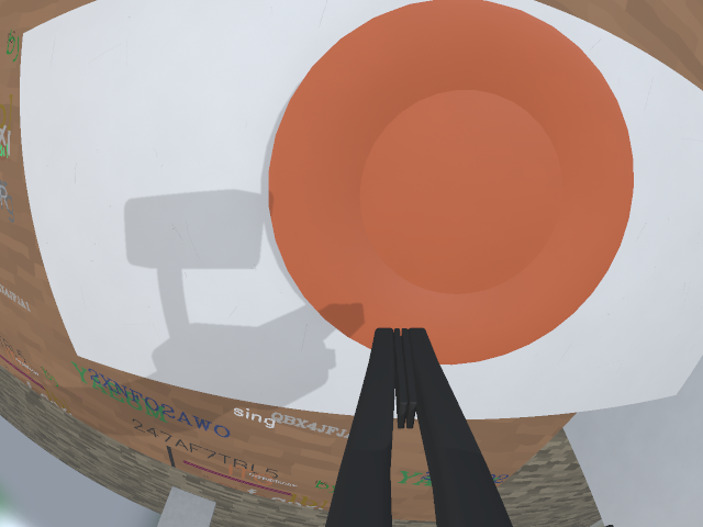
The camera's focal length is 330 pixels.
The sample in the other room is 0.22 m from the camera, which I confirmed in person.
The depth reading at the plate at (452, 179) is 0.14 m.
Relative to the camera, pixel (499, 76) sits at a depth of 0.12 m.
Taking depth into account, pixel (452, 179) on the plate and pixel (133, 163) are 0.17 m apart.
